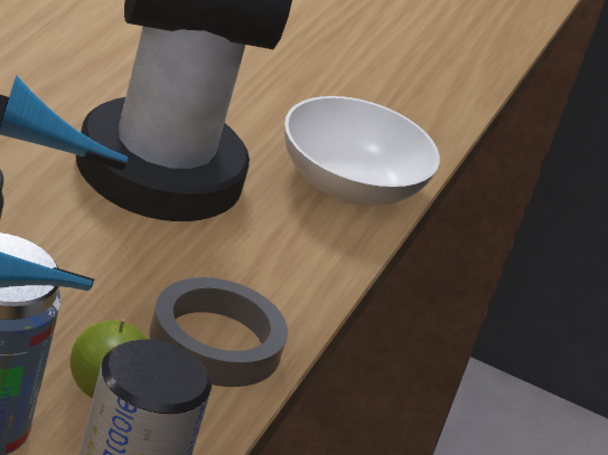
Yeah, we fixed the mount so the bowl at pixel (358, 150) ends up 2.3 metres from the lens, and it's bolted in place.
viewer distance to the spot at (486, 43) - 2.61 metres.
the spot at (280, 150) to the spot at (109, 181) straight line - 0.25 metres.
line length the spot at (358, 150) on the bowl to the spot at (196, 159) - 0.25 metres.
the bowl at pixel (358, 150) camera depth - 2.3 metres.
